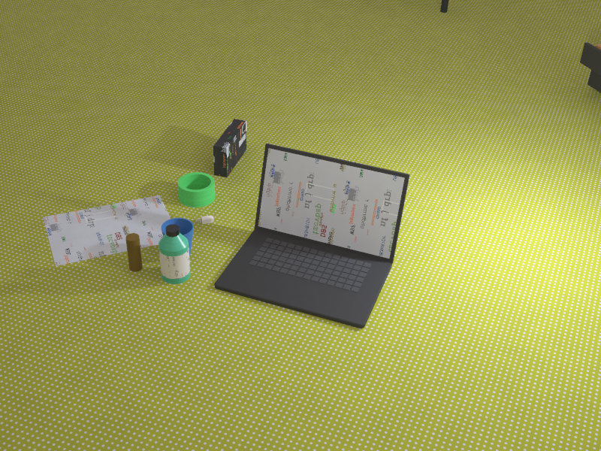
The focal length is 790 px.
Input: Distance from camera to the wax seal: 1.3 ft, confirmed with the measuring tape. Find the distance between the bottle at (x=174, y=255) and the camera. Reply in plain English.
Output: About 5.7 ft from the camera.
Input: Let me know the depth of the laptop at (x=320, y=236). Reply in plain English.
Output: Roughly 6.2 ft.
